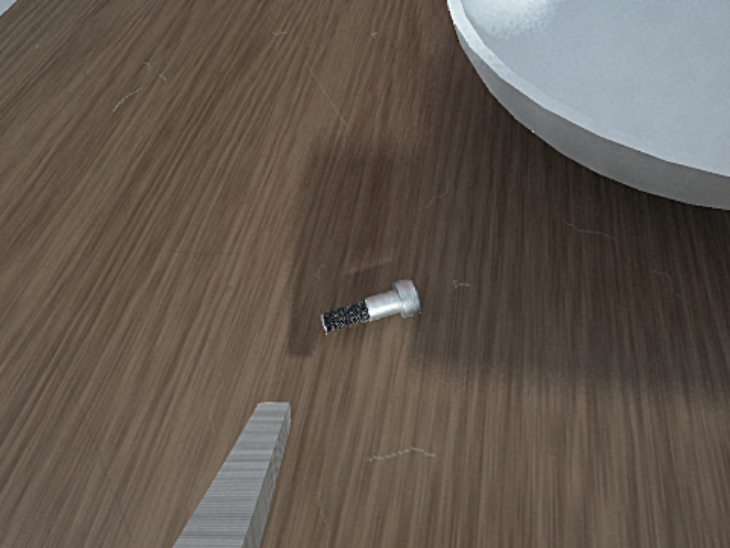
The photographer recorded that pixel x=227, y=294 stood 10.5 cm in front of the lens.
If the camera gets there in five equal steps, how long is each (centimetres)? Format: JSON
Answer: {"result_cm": 2.1}
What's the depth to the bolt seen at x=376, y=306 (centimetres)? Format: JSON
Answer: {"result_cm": 9.4}
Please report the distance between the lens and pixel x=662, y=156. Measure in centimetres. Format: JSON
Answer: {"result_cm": 7.6}
